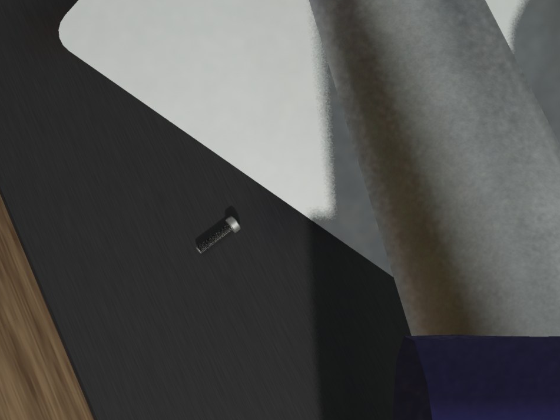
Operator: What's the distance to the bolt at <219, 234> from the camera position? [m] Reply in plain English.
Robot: The z-distance from the camera to the bolt at <219, 234> is 0.563 meters.
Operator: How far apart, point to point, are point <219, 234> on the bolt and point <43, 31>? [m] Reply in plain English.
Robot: Measured in 3D, the distance from point <219, 234> on the bolt to point <43, 31> is 0.172 meters.
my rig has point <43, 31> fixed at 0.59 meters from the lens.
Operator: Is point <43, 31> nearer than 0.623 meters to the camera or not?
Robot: Yes.
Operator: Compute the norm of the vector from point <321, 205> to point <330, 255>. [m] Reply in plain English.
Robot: Measured point to point, point <321, 205> and point <330, 255> are 0.029 meters apart.
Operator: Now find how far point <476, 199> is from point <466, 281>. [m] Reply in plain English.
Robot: The Euclidean distance from point <466, 281> to point <476, 199> measures 0.023 meters.
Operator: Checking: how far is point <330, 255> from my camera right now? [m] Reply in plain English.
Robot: The distance from the camera to point <330, 255> is 0.551 meters.
